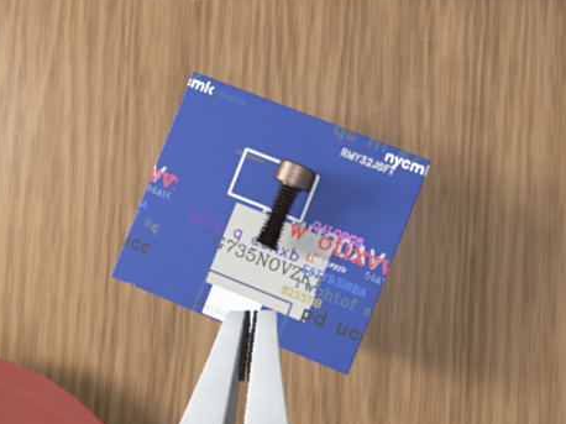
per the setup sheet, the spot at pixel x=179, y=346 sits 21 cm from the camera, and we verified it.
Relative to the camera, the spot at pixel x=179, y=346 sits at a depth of 21 cm.
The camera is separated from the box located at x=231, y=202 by 17 cm.
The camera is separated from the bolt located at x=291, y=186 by 15 cm.
